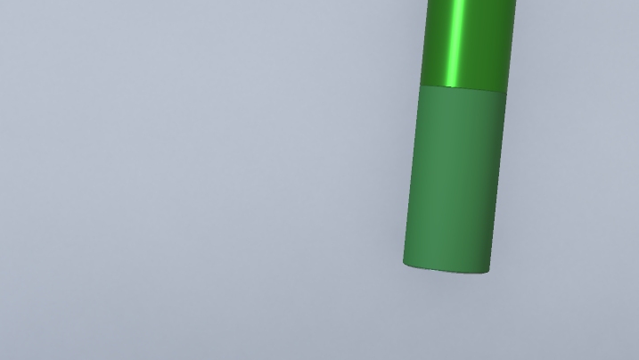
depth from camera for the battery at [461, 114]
Roughly 25 cm

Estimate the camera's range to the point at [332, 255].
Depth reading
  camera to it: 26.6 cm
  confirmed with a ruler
26.6 cm

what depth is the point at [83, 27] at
Roughly 26.4 cm

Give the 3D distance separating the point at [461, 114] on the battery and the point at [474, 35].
Roughly 1.3 cm

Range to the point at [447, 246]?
Roughly 25.2 cm

